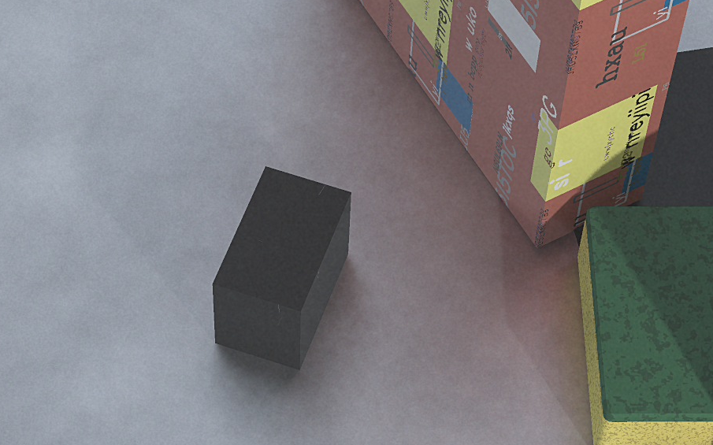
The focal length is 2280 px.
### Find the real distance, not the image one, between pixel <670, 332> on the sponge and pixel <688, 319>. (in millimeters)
About 10 mm.

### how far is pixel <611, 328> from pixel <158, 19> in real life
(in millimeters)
About 269 mm.

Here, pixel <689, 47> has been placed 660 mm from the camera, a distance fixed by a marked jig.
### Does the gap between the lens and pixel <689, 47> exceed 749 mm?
No.

